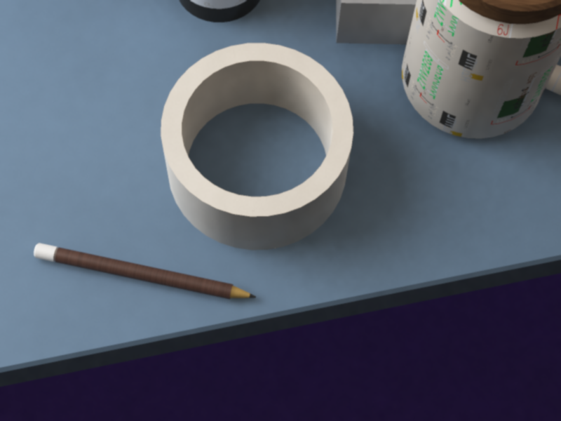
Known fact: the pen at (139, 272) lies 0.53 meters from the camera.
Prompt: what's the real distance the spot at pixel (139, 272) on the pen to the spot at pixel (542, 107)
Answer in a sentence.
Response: The segment joining the spot at pixel (139, 272) on the pen and the spot at pixel (542, 107) has a length of 0.212 meters.

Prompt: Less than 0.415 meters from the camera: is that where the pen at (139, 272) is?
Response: no

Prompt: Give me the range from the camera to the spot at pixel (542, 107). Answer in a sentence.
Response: Seen from the camera, the spot at pixel (542, 107) lies at a depth of 0.572 meters.

